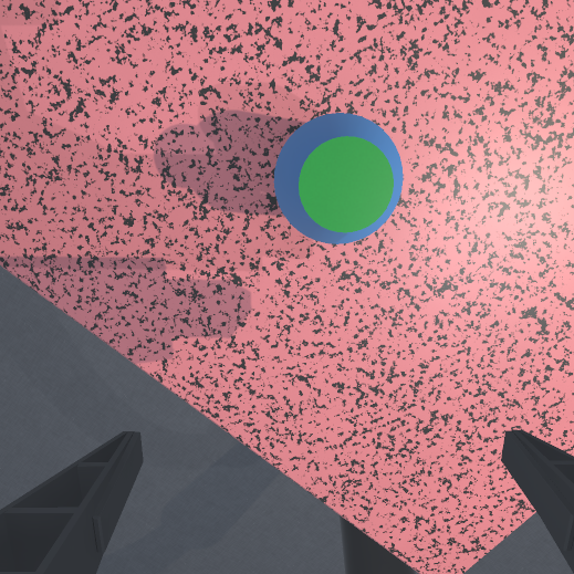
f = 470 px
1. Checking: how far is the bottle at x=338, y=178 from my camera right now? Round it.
Approximately 15 centimetres.
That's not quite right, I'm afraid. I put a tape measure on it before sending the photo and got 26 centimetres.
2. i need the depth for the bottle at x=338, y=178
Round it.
26 centimetres.
